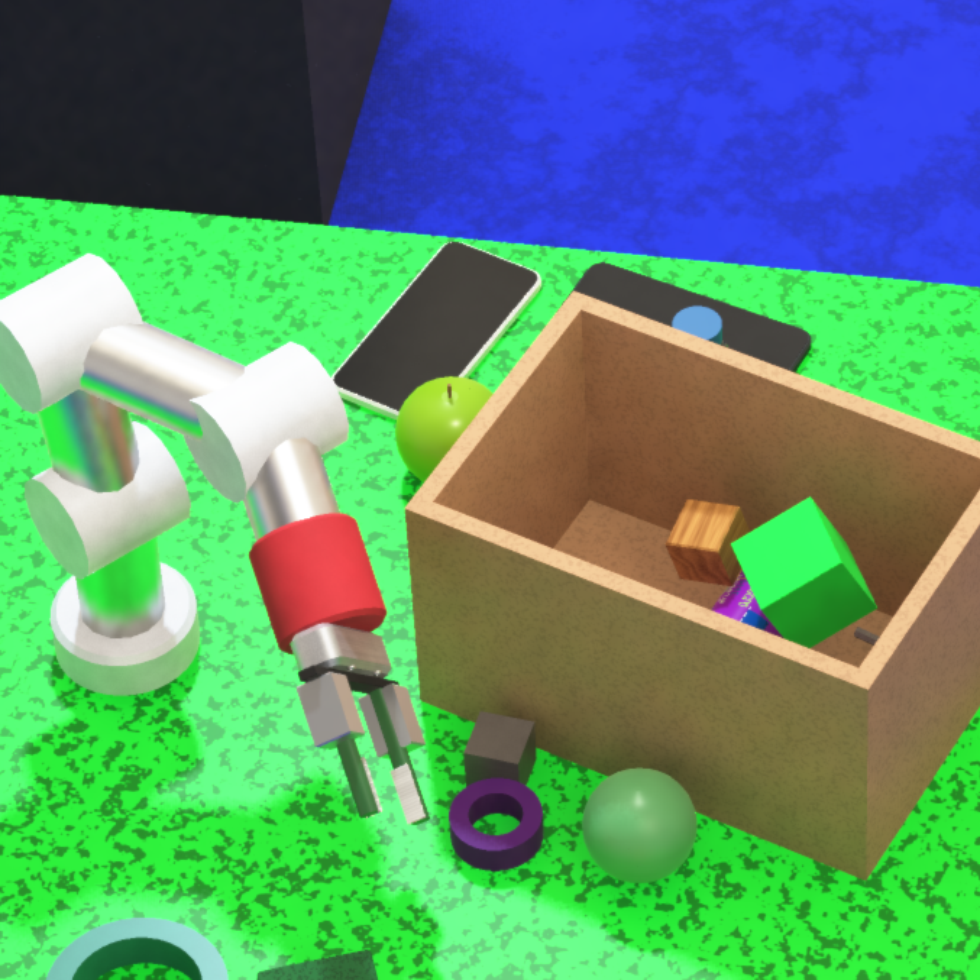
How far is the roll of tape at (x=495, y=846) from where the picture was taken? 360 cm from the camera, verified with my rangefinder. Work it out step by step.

Depth ≈ 360.0 cm, as given
No estimate is needed, so the answer is 360.0 cm.
